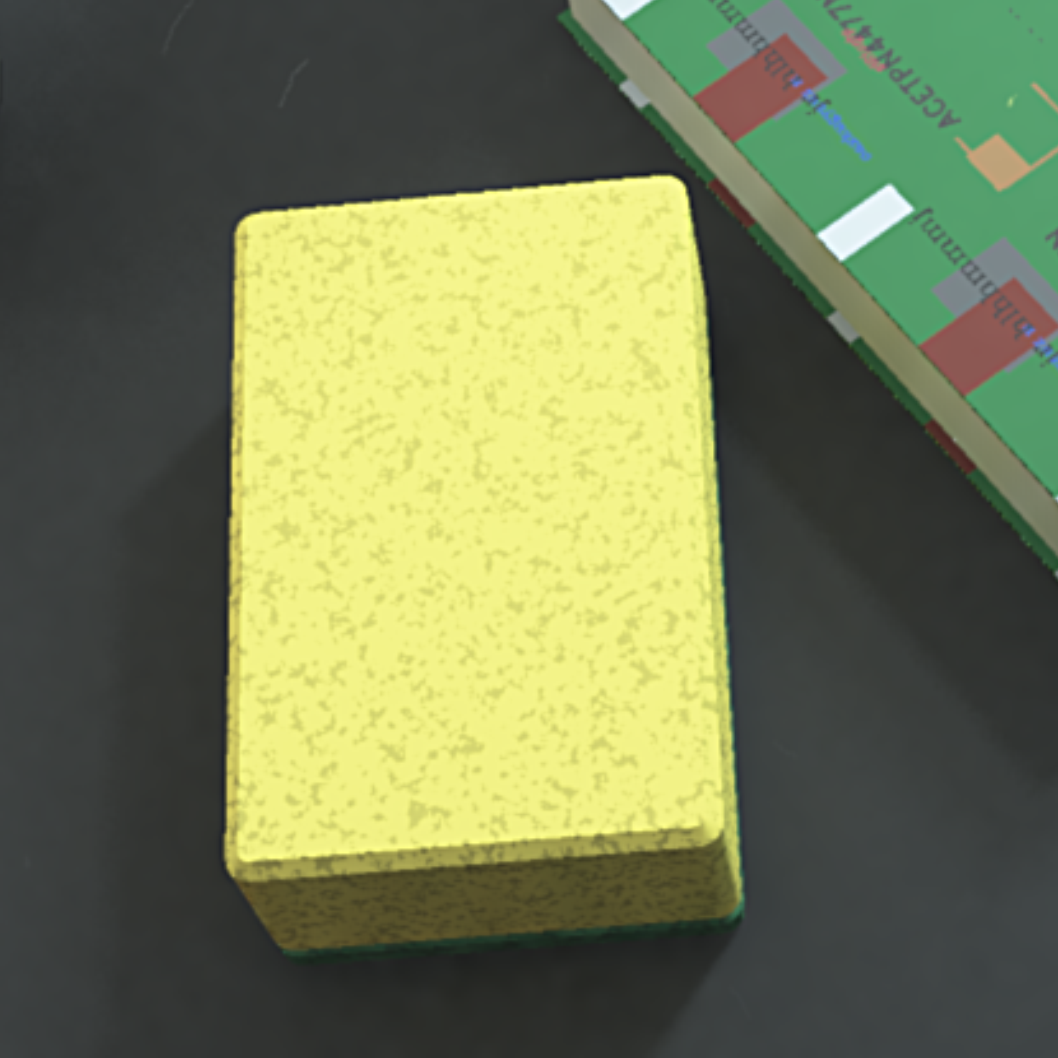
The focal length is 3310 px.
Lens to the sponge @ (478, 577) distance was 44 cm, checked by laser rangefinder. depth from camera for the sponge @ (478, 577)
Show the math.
Depth ≈ 44.0 cm (as stated)
There's nothing to calculate: the depth is 44.0 cm.
